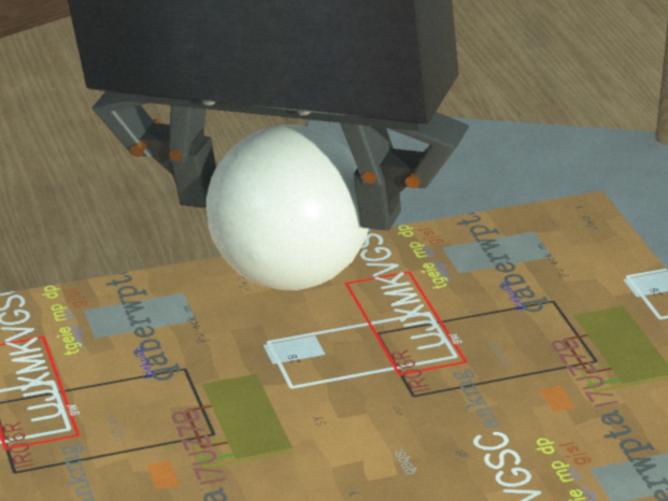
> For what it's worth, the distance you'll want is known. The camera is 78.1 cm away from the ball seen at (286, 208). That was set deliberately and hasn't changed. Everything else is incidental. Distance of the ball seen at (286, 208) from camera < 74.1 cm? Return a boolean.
False
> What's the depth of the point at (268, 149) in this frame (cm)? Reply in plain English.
It's 79 cm away.
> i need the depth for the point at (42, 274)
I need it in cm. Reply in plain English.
333.9 cm.
